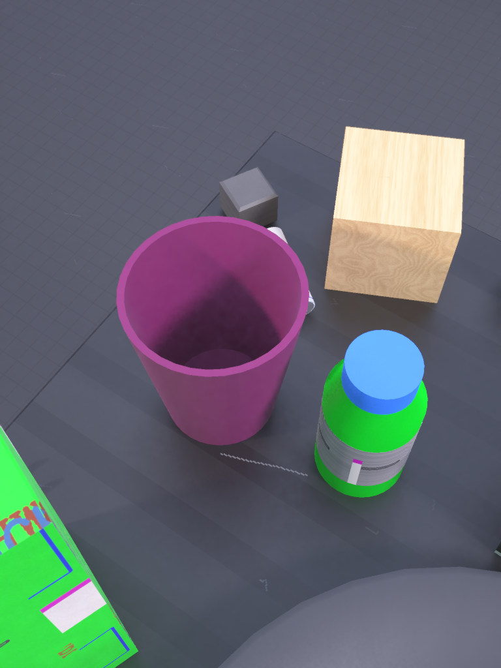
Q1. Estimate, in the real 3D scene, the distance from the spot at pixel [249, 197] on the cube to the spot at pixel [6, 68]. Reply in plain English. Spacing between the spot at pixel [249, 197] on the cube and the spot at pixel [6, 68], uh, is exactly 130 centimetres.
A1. The 3D distance between the spot at pixel [249, 197] on the cube and the spot at pixel [6, 68] comes to 130 centimetres.

